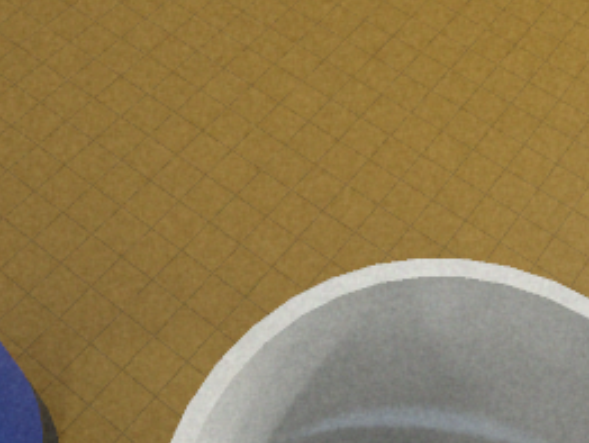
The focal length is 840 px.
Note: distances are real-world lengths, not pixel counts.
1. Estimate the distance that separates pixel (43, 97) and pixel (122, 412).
4 inches.
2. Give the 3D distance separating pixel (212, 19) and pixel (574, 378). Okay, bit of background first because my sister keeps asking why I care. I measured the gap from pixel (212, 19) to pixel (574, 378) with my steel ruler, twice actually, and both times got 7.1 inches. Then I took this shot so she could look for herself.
7.1 inches.
